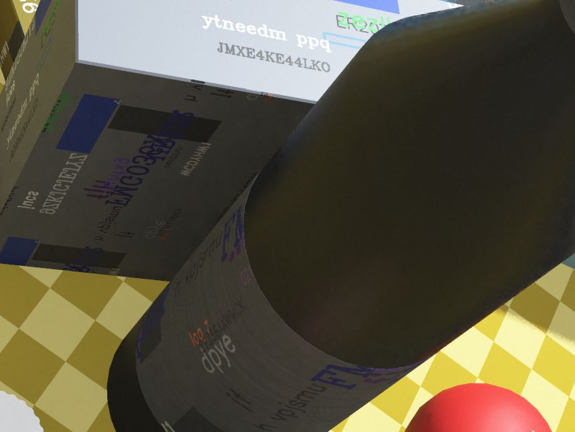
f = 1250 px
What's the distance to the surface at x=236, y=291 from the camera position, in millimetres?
approximately 423 mm
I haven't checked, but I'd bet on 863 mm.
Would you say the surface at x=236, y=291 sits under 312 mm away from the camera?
no
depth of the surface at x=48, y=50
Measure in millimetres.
approximately 459 mm
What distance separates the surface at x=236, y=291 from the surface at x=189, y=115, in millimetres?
approximately 71 mm
